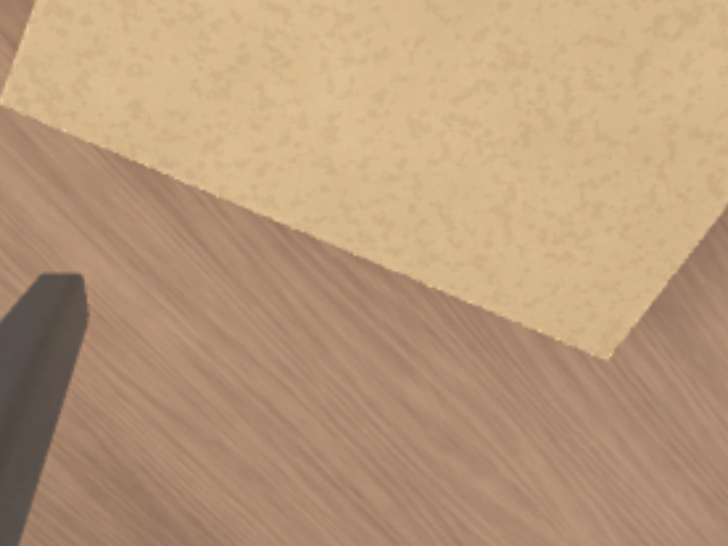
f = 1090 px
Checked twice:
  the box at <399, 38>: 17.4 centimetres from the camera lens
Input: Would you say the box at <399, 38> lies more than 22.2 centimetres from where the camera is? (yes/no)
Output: No.
